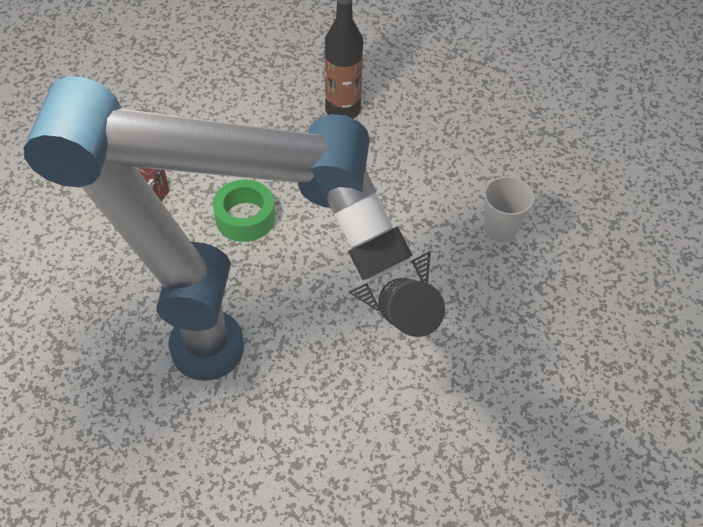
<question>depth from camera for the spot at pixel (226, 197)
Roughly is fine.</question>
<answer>About 177 cm from the camera.</answer>
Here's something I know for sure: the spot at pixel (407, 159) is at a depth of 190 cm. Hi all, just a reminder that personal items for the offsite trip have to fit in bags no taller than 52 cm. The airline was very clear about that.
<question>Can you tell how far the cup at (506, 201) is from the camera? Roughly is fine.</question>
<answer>That's 178 cm.</answer>
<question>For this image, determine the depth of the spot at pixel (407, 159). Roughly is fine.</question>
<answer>That's 190 cm.</answer>
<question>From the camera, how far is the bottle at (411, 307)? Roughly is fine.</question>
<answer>Depth: 128 cm.</answer>
